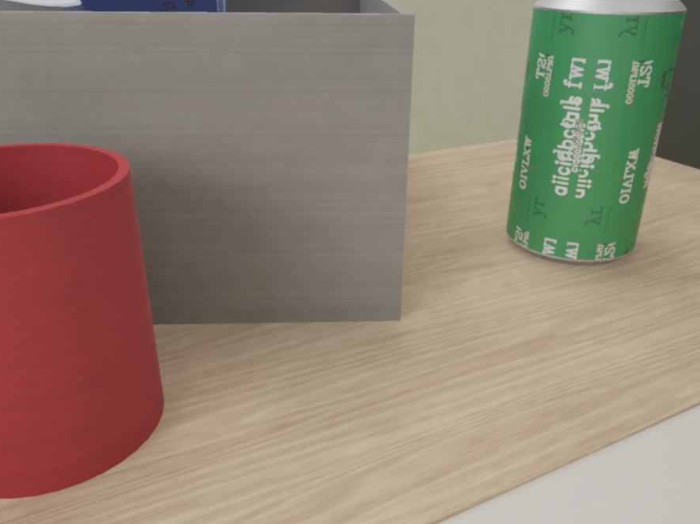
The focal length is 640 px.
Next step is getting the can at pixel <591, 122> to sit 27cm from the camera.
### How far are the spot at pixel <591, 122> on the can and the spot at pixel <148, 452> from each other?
22.6cm

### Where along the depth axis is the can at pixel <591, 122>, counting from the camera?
28.6cm

